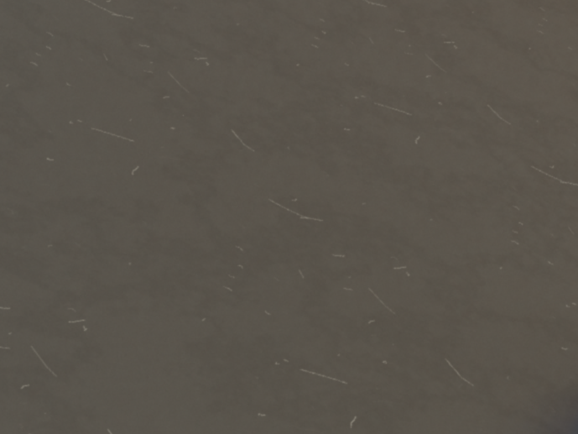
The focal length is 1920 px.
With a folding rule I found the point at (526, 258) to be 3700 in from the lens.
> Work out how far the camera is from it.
3700 in can't be right. It looks like about 45.3 in.
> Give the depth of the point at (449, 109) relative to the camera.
around 50.3 in
